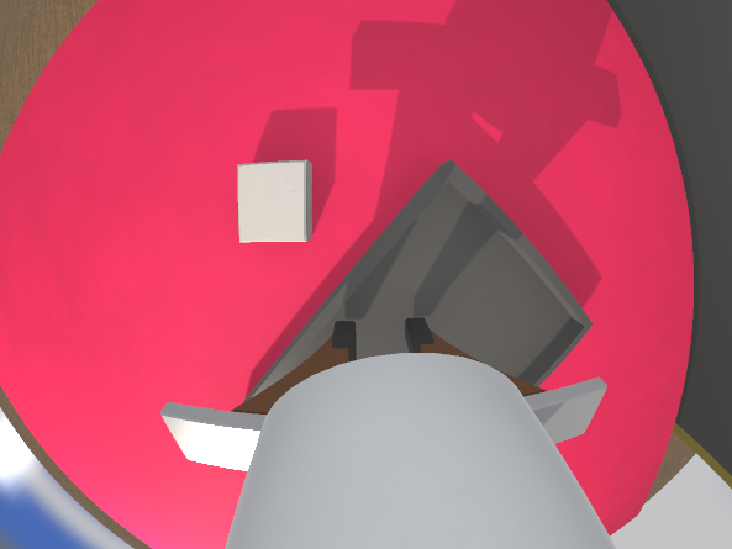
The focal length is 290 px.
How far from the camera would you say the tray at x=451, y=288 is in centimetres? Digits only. 13.3
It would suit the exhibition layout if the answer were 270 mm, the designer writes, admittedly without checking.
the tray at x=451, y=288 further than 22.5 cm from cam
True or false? false
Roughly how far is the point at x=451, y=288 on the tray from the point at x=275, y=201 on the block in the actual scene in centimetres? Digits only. 8.7
